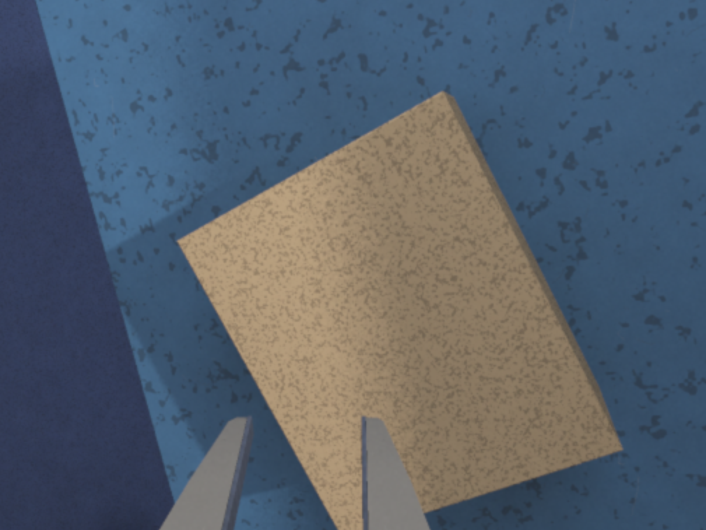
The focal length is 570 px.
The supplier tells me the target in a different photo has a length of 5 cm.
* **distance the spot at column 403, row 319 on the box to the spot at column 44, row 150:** 117 cm
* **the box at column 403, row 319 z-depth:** 23 cm
